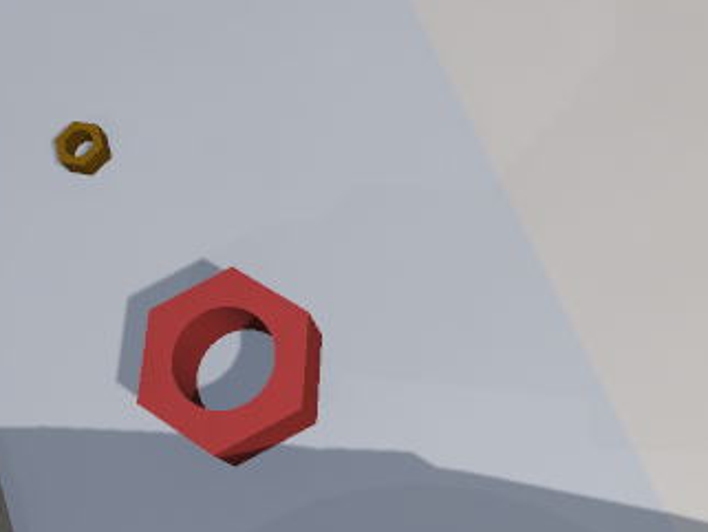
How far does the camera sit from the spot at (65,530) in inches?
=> 8.3 inches
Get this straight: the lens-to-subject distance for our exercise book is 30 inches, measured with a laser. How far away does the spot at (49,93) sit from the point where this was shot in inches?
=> 10 inches
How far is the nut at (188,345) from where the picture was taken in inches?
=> 8.2 inches
